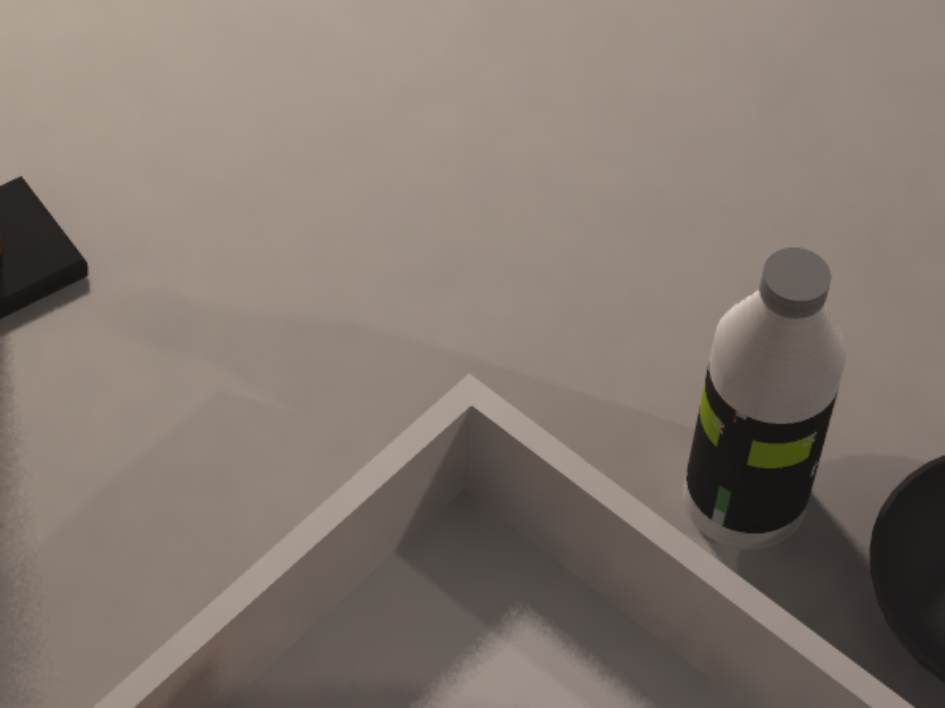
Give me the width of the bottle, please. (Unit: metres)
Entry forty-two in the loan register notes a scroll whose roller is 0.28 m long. 0.06 m
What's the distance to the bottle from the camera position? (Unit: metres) 1.37 m
